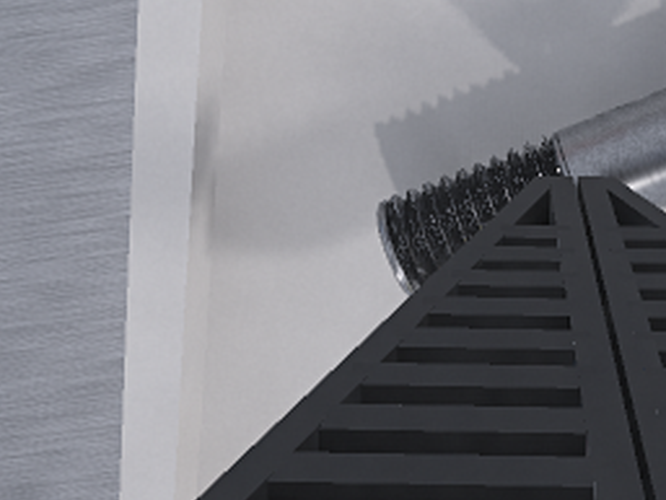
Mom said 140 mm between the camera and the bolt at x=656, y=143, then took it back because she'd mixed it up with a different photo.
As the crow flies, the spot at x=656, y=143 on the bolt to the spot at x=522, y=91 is 26 mm.
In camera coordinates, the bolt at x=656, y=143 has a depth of 149 mm.
